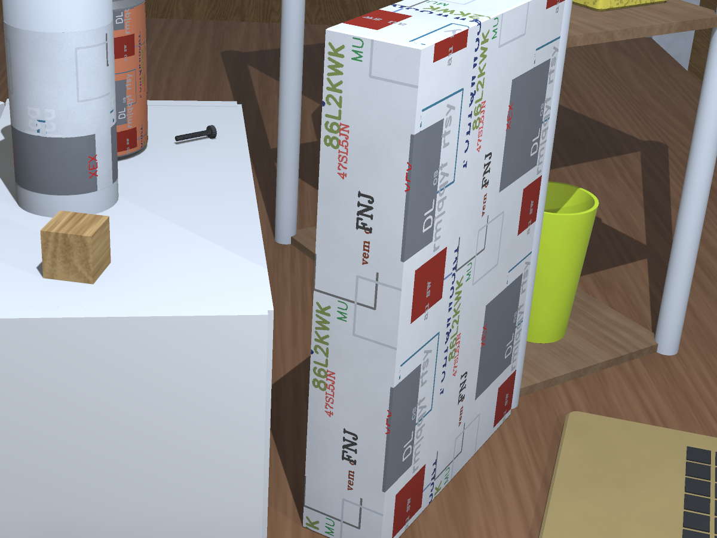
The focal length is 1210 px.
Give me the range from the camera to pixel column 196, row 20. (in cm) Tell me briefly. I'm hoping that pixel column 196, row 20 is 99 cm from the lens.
I'd say 181 cm.

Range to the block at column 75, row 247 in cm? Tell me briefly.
It's 65 cm away.

